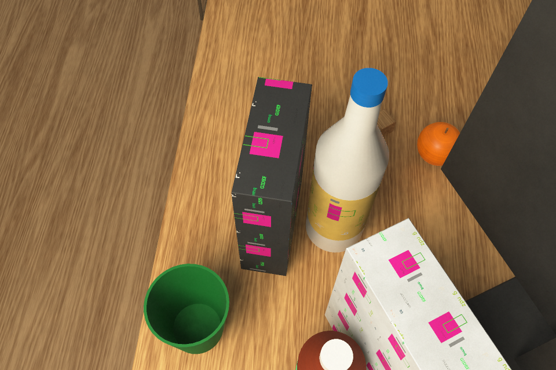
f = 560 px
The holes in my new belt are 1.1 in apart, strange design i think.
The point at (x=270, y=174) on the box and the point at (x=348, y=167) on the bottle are 3 in apart.
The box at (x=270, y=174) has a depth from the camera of 21 in.
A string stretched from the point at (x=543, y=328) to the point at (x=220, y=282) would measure 15 in.
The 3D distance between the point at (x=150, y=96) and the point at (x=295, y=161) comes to 52 in.
